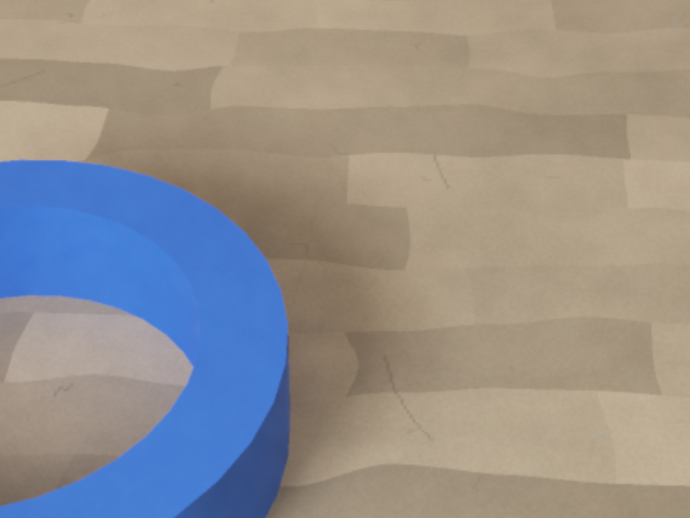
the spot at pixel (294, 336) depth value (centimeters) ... 26.7
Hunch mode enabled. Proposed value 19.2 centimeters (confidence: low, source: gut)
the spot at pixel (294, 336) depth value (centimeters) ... 26.7
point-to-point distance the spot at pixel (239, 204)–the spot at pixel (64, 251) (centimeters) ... 4.8
